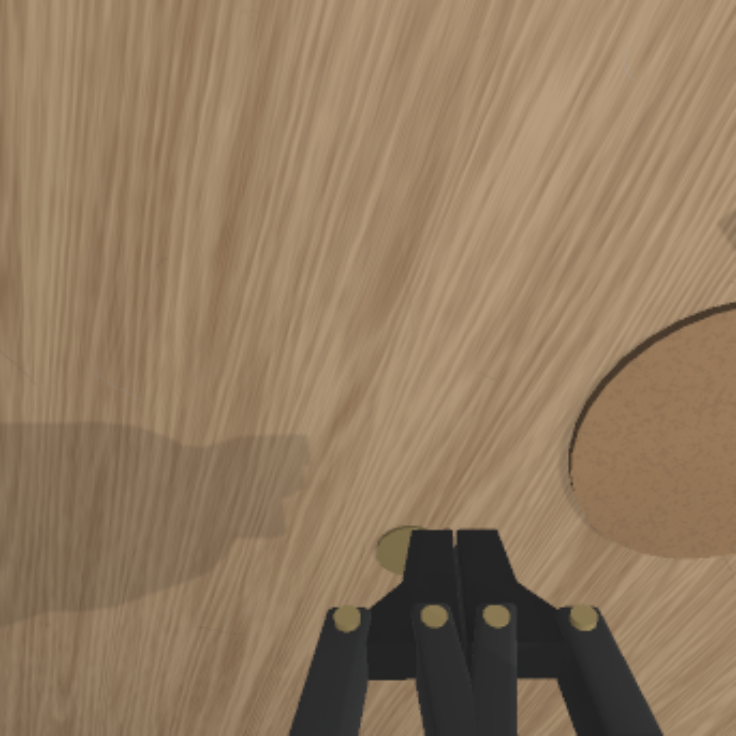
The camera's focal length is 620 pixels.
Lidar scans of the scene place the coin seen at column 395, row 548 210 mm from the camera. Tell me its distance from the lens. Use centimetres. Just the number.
21
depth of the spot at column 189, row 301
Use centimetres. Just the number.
17.1
